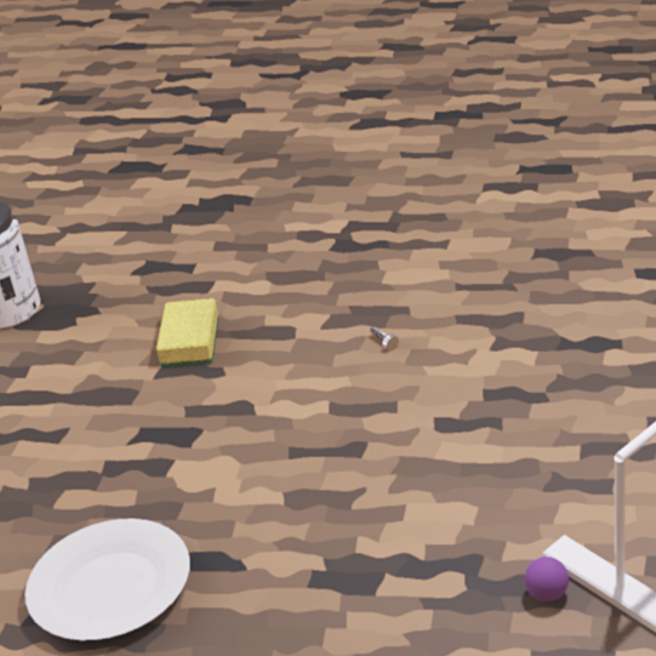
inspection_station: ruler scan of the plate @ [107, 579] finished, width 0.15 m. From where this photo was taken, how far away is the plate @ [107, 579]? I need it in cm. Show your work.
Real size = 15.0 cm, as given
Endpoints: (27, 606), (187, 552)
Size in pixels = sqrt((187 - 27)^2 + (606 - 552)^2) = 169 px
Focal length ≈ 1420 px
Depth = focal length * real size / size in pixels = 1420 * 15.0 / 169 = 126.0 cm
